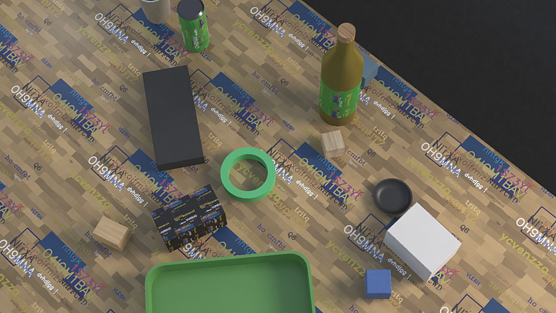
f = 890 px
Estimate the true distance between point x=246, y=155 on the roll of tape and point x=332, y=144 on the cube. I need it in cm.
17 cm
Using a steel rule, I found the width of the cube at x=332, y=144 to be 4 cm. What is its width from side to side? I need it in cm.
4 cm
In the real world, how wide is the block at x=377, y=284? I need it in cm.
4 cm
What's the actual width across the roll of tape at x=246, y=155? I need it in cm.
10 cm
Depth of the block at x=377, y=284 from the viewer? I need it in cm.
152 cm
